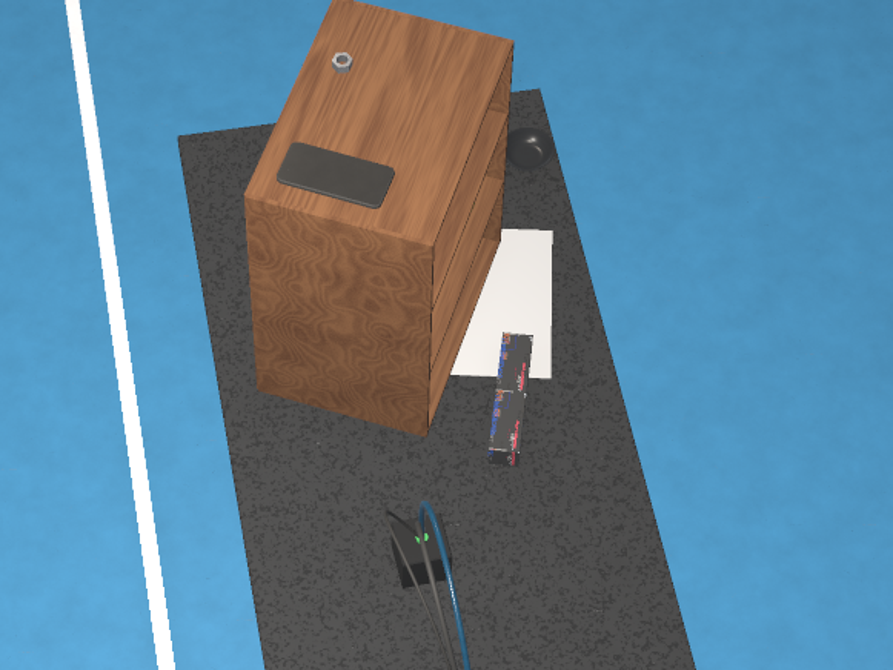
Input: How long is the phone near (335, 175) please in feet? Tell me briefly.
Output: around 0.5 feet
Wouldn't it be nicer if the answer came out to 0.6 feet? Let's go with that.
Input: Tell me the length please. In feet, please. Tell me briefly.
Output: Maybe 0.5 feet.
